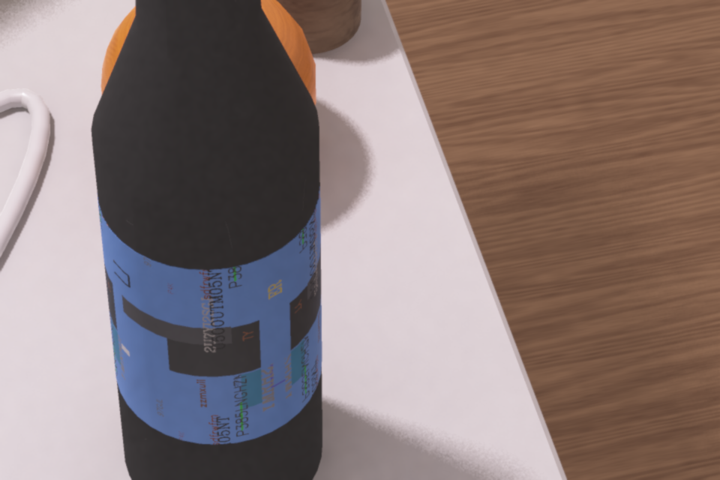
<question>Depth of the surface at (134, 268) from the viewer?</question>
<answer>I'd say 0.7 m.</answer>
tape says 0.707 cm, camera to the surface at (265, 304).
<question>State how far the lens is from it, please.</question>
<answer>0.707 cm can't be right. It looks like about 0.707 m.</answer>
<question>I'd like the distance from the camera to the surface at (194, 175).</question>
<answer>Roughly 0.668 m.</answer>
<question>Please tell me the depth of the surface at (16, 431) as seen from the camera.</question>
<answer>Approximately 0.799 m.</answer>
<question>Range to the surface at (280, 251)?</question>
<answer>Its depth is about 0.696 m.</answer>
